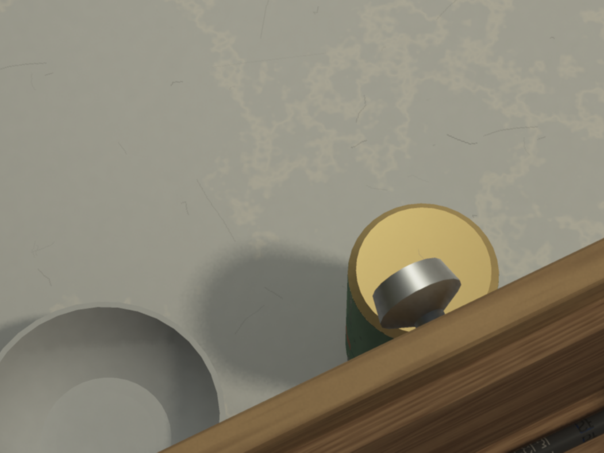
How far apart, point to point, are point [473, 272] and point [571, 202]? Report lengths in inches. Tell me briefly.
Looks like 6 inches.
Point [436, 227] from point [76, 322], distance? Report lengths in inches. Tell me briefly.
roughly 8 inches
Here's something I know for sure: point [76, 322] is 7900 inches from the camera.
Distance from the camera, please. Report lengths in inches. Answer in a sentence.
7900 inches can't be right. It looks like about 42.5 inches.
